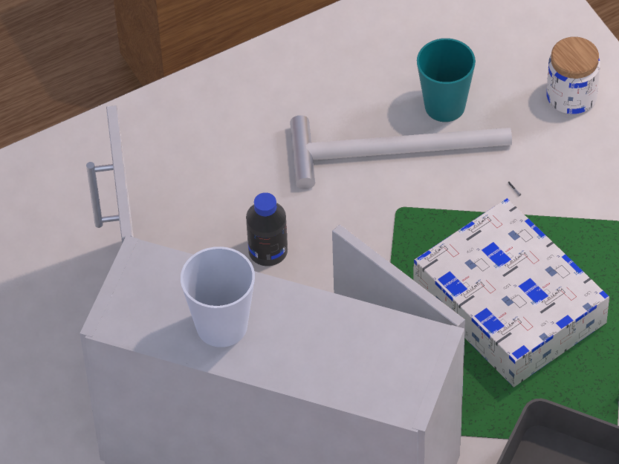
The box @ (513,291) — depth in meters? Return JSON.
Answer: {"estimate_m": 3.8}
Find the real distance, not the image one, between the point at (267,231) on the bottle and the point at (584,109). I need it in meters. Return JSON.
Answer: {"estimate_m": 0.51}
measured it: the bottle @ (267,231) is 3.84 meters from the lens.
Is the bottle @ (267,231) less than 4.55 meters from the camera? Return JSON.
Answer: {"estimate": true}
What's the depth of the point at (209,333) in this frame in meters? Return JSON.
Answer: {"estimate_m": 3.45}
